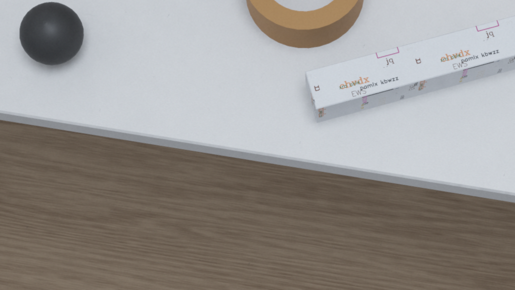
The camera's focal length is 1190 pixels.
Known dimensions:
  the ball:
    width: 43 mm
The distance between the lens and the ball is 801 mm.
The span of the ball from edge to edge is 43 mm.
